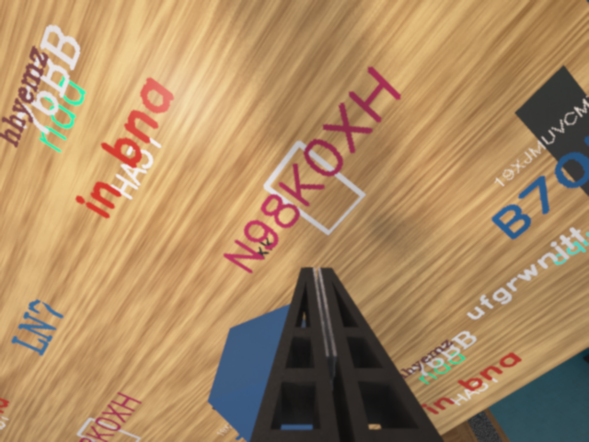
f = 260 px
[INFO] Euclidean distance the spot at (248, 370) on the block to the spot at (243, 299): 50mm
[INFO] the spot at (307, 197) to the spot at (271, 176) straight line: 26mm
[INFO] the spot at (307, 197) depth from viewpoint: 165mm
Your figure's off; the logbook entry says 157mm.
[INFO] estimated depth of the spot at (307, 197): 157mm
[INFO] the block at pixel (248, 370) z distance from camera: 153mm
